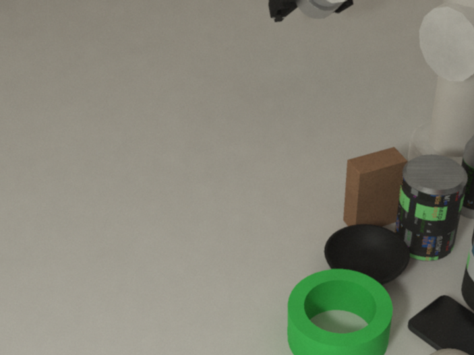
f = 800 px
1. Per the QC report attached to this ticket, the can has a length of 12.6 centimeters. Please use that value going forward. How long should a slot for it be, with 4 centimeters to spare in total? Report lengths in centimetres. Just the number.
16.6
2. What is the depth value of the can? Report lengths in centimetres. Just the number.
90
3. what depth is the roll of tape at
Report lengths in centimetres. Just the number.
79.9
